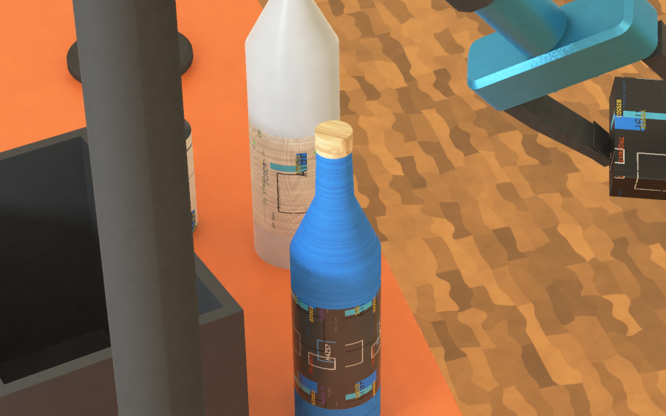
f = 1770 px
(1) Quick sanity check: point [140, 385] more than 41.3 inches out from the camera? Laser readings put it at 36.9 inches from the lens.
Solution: no
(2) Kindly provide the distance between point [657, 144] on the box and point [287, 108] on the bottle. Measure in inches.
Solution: 15.1 inches
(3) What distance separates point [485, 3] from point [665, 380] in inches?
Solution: 67.8 inches
